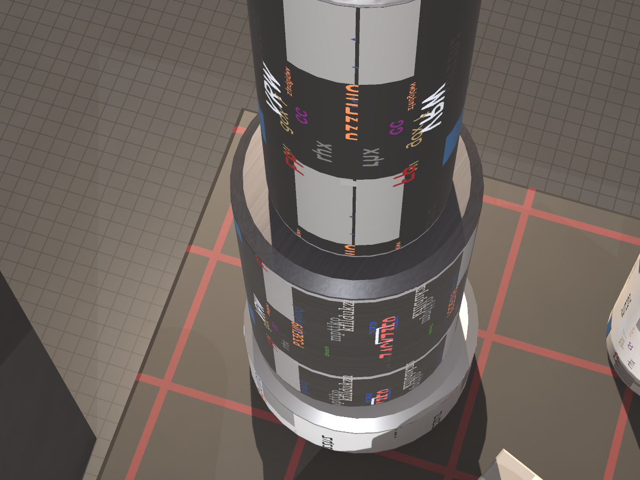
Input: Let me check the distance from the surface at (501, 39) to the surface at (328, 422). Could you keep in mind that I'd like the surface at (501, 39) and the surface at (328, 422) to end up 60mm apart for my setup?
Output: 1018mm
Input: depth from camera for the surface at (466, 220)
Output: 402mm
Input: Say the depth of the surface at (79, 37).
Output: 1465mm
